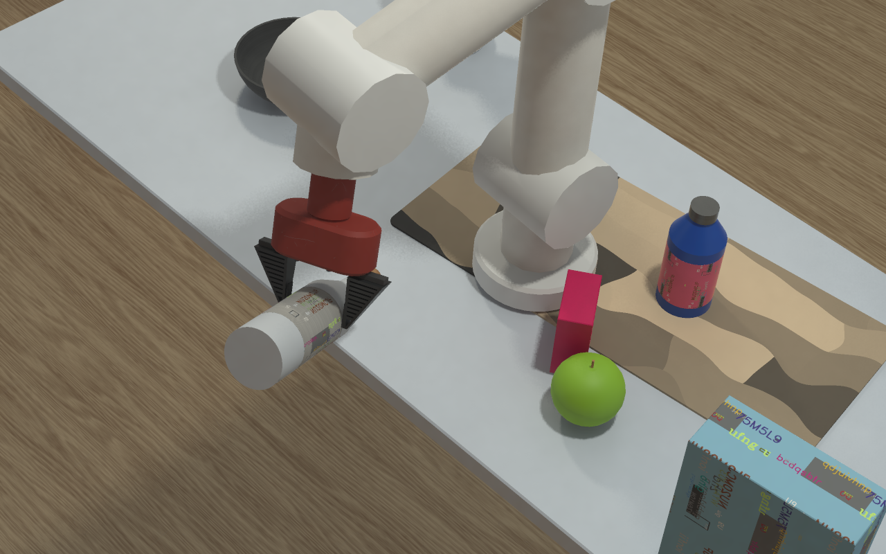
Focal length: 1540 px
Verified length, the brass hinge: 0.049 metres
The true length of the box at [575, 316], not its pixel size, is 0.1 metres.
